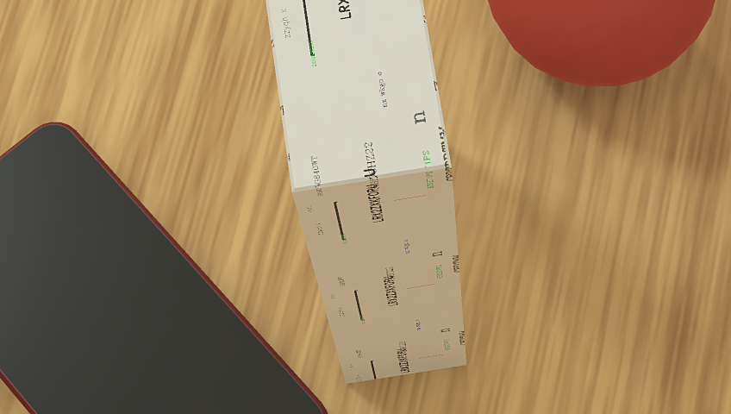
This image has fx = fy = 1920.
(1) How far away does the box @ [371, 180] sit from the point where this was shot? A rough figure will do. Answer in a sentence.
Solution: Measured from the camera, the box @ [371, 180] is 19 inches away.
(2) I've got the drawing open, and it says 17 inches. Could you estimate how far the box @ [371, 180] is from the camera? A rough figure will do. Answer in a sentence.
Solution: The distance from the camera to the box @ [371, 180] is 17 inches.
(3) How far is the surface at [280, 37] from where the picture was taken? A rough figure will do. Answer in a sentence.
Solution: The camera sees the surface at [280, 37] at a depth of 18 inches.
